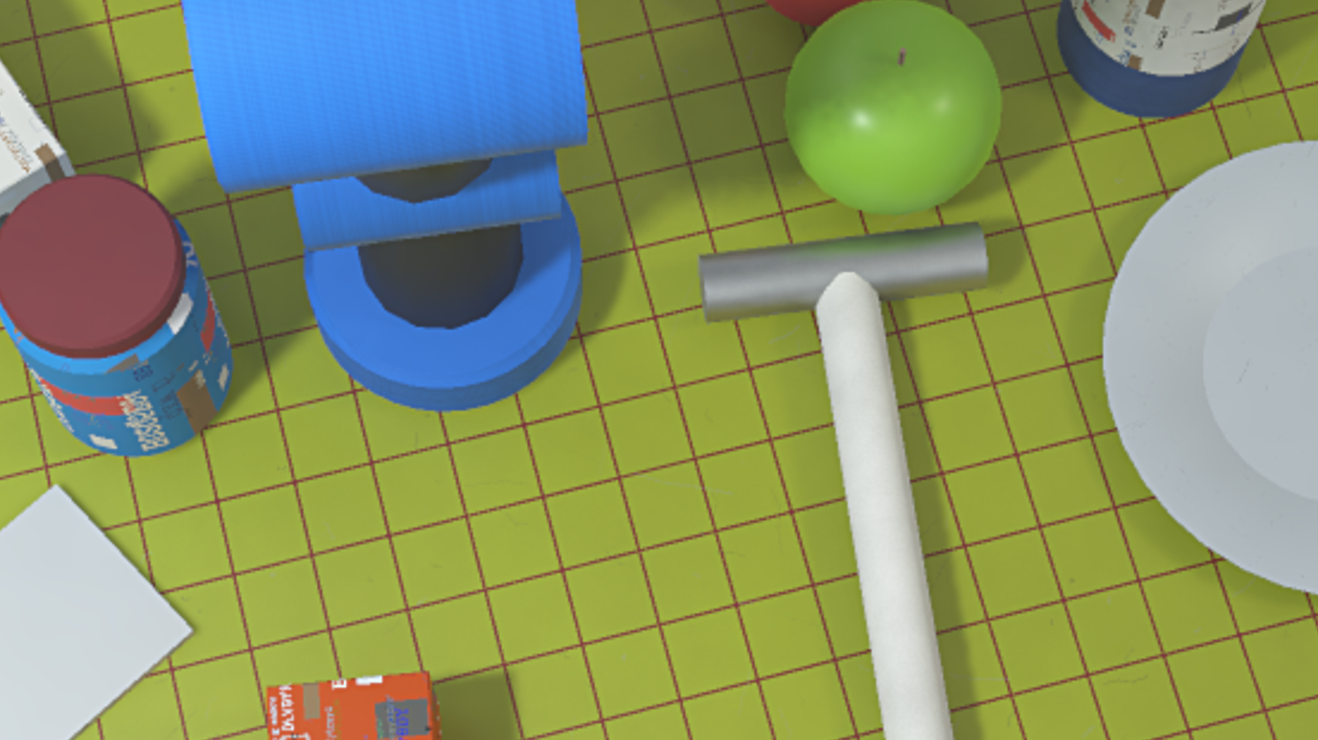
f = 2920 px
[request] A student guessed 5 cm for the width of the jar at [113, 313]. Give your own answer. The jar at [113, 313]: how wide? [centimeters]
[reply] around 6.9 cm
